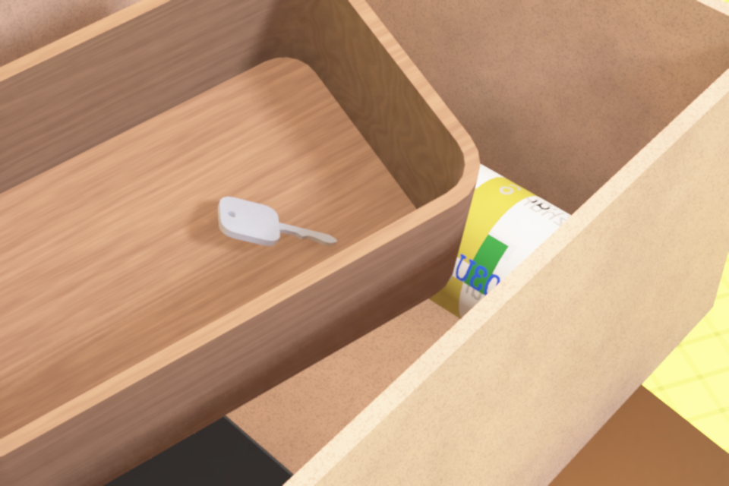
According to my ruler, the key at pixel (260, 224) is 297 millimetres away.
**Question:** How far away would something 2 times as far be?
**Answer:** 594 millimetres

